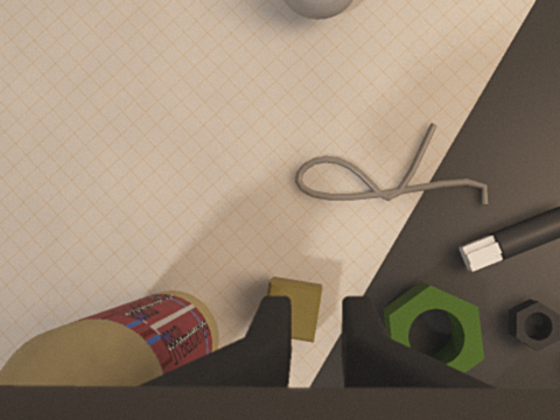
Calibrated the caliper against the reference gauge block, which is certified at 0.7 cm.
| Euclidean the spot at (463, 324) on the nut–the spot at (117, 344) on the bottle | 14.2 cm |
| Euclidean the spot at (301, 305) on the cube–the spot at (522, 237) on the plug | 10.3 cm |
